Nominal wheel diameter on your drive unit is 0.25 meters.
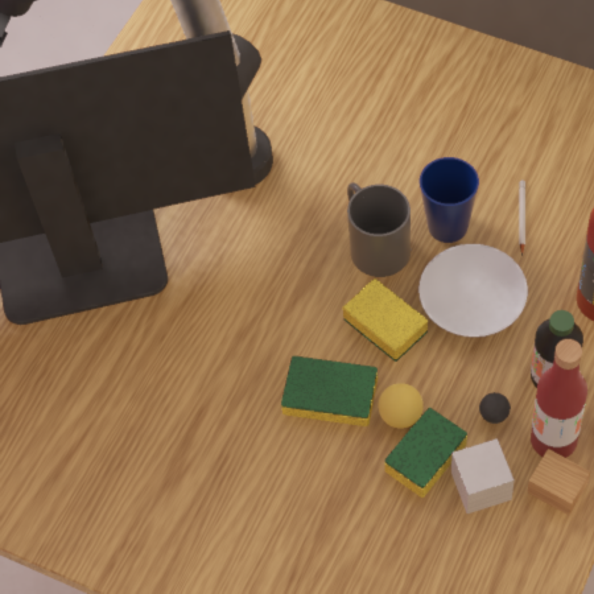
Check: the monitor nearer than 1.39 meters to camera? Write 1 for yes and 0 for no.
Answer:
0
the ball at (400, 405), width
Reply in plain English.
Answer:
In reality, the ball at (400, 405) is 0.05 meters wide.
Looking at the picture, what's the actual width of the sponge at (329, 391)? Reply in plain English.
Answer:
The span of the sponge at (329, 391) from edge to edge is 0.08 meters.
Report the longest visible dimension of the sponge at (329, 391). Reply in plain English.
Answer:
The overall length of the sponge at (329, 391) works out to 0.11 meters.
